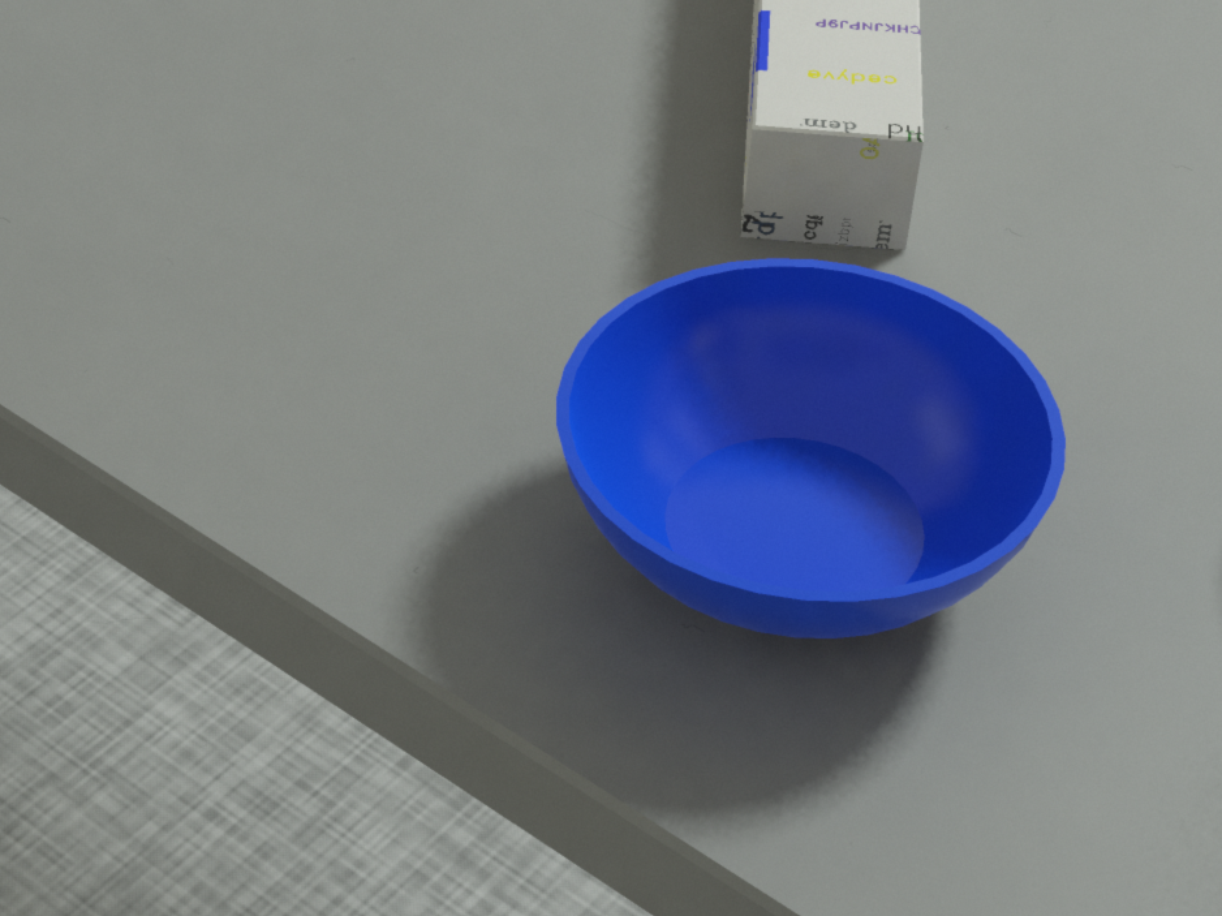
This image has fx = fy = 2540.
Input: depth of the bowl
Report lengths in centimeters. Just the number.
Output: 62.4
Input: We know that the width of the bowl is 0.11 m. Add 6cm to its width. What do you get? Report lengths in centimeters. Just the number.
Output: 17
